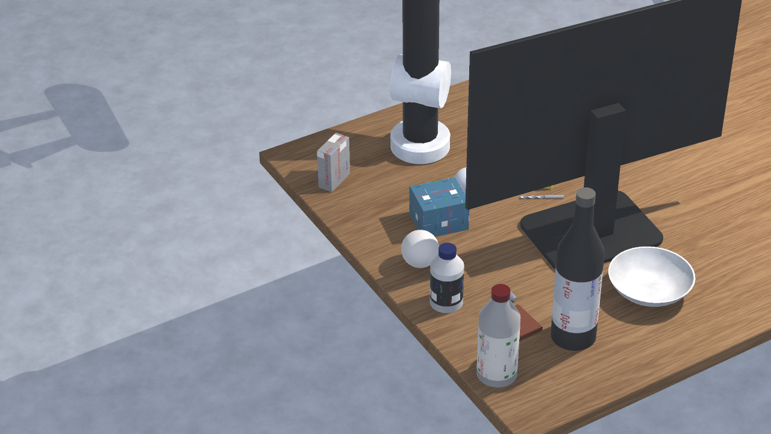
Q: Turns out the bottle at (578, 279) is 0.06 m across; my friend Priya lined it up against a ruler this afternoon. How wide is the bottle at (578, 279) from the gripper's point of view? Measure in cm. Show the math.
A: True size = 6.0 cm (given)
So the width is 6.0 cm.
